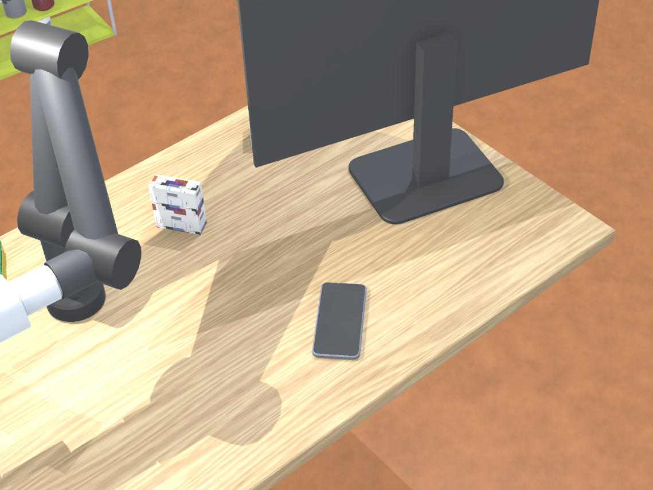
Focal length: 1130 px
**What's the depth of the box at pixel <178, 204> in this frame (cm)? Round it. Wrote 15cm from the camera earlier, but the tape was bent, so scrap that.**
175

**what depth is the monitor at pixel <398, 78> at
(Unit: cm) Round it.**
170

